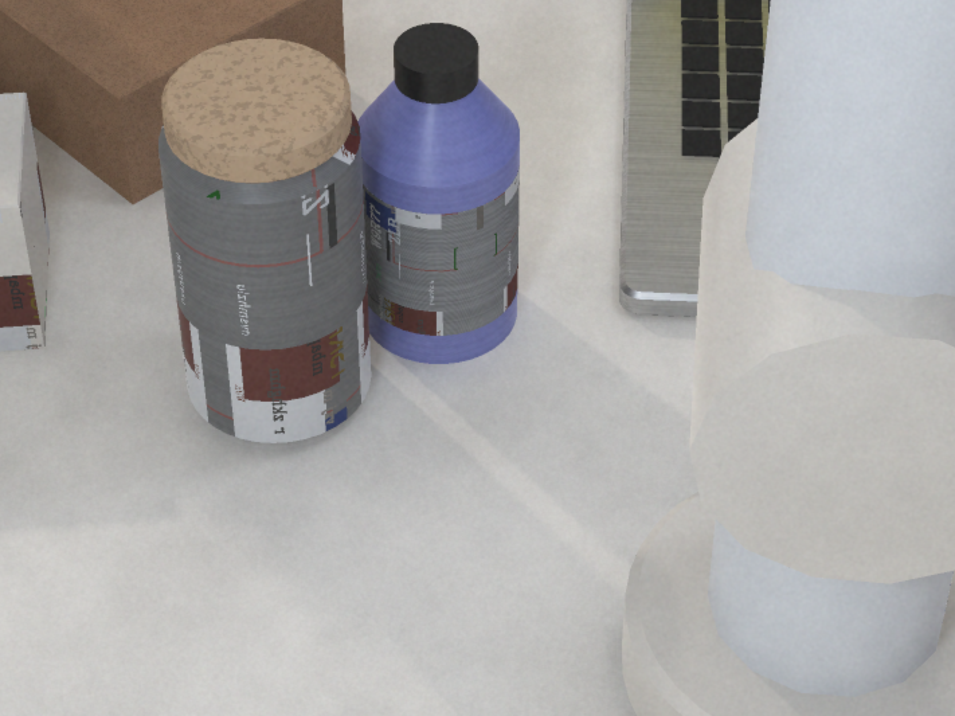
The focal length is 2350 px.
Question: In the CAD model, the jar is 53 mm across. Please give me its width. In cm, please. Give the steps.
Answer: Real span = 5.3 cm (as stated)
So the width is 5.3 cm.
